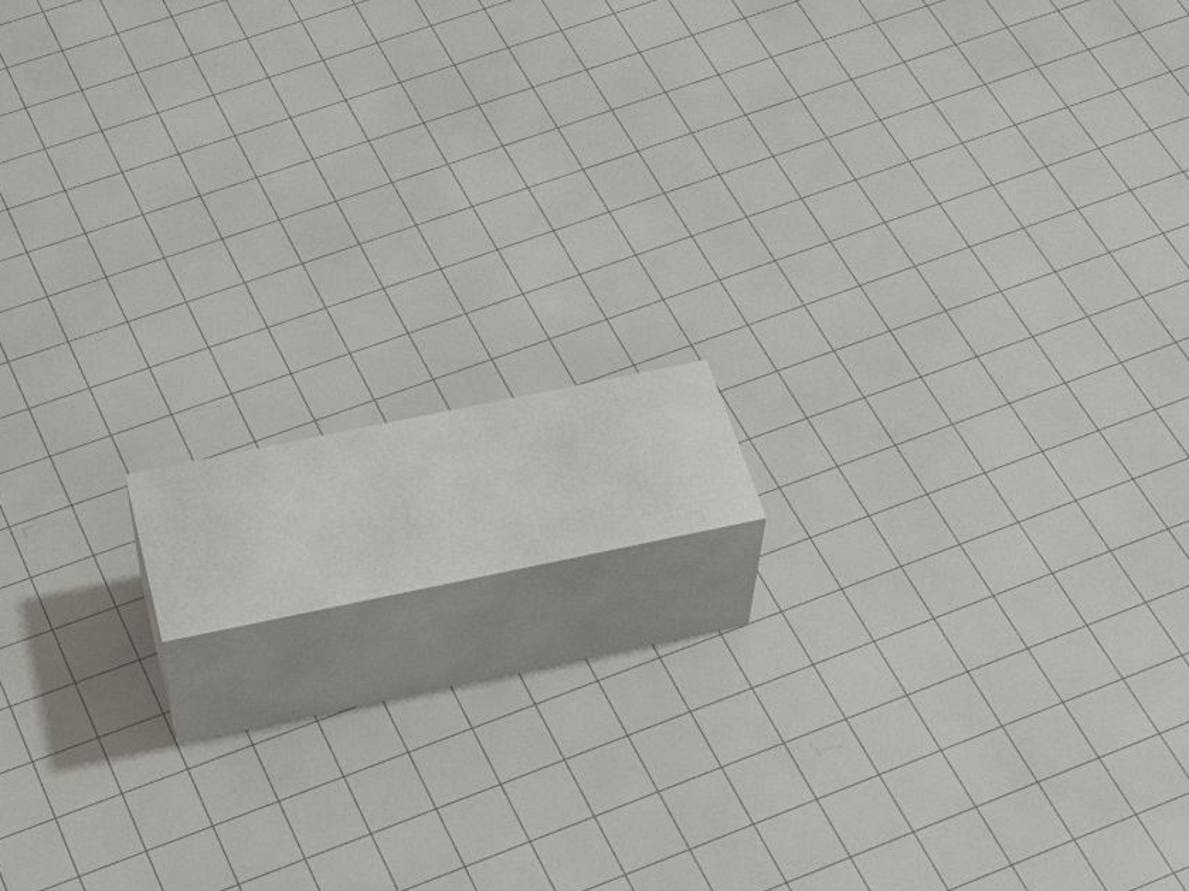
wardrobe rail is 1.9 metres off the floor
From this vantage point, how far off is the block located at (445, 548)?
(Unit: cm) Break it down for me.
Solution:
Actual span ≈ 14.7 cm
Edges: (147, 610), (753, 483)
Span in the image = √((753 − 147)² + (610 − 483)²) = 619 px
Focal length ≈ 2860 px
Distance = focal length × actual span ÷ span in the image = 2860 × 14.7 ÷ 619 = 67.9 cm
